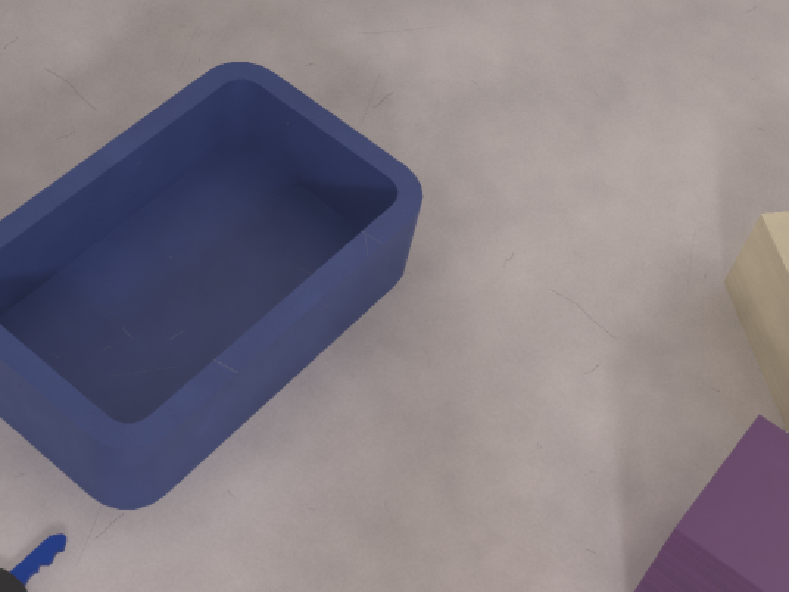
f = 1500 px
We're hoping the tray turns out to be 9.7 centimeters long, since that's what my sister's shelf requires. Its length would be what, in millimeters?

142 millimeters

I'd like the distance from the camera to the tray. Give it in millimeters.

479 millimeters

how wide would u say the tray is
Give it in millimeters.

93 millimeters

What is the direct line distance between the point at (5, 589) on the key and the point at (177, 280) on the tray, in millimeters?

116 millimeters

